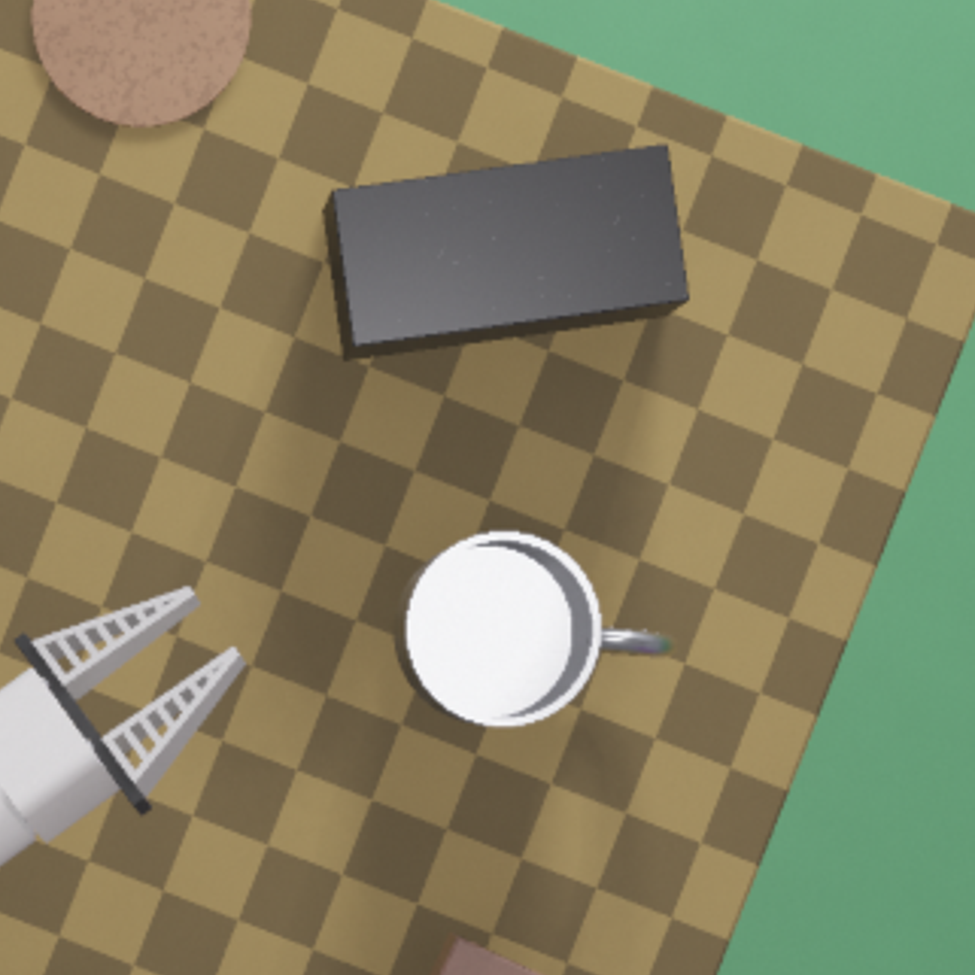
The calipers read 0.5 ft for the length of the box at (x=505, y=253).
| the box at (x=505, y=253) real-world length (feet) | 0.5 |
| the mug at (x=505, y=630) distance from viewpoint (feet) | 6.6 |
